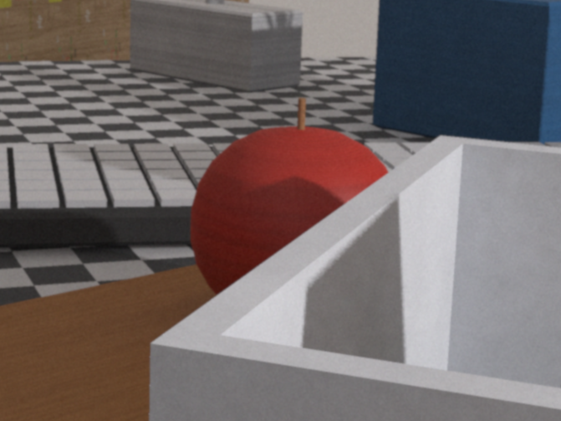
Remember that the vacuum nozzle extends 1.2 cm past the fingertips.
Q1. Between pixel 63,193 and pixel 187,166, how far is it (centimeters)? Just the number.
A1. 7.1

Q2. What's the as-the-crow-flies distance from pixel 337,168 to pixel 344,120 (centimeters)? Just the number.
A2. 41.9

